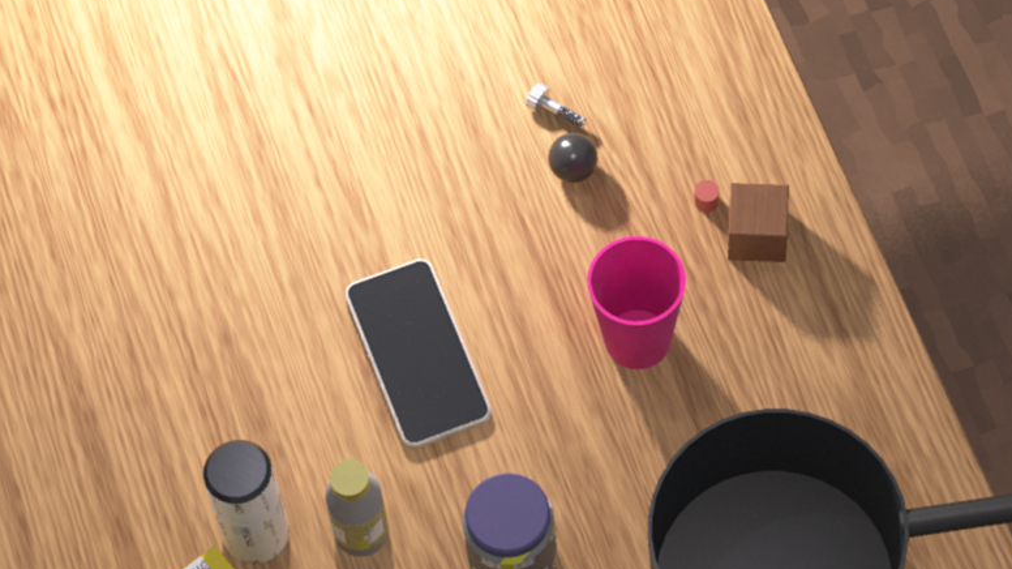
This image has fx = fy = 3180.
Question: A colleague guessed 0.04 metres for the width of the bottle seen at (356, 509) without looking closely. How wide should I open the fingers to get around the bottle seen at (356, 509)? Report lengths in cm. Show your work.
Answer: Distance from the camera ≈ 247.1 cm
Opposite edges: (329, 514), (382, 501)
Apparent size = sqrt((382 - 329)^2 + (514 - 501)^2) = 55 px
Actual size = distance from the camera * apparent size / focal length = 247.1 * 55 / 3180 = 4.3 cm
